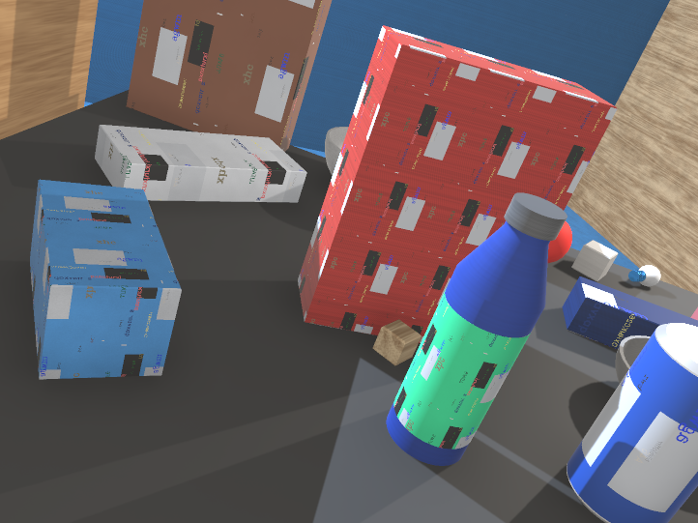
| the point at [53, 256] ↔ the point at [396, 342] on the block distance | 247 mm |
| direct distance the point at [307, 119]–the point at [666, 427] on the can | 3455 mm |
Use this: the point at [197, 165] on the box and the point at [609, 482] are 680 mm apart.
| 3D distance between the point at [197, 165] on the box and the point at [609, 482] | 680 mm |
